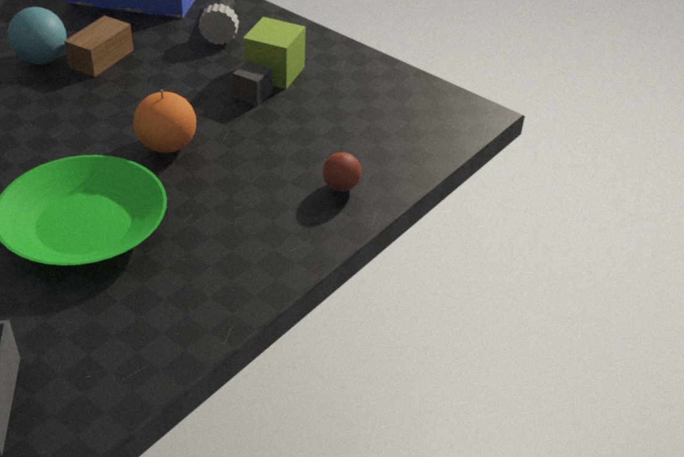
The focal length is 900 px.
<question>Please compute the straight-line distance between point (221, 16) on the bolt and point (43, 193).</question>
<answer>35 centimetres</answer>
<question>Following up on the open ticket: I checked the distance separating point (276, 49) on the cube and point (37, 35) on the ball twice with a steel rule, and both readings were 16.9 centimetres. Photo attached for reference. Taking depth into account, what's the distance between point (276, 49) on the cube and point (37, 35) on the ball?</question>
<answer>16.9 centimetres</answer>
